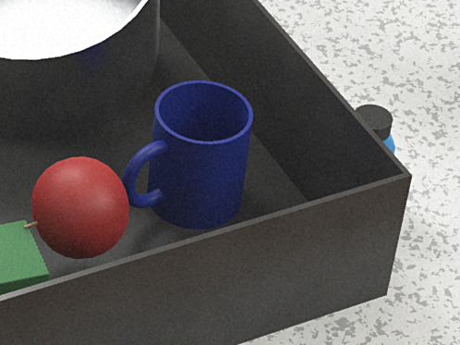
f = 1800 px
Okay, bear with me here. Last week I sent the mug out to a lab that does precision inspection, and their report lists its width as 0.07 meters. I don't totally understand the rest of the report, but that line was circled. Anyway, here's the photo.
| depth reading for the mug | 1.22 meters |
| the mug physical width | 0.07 meters |
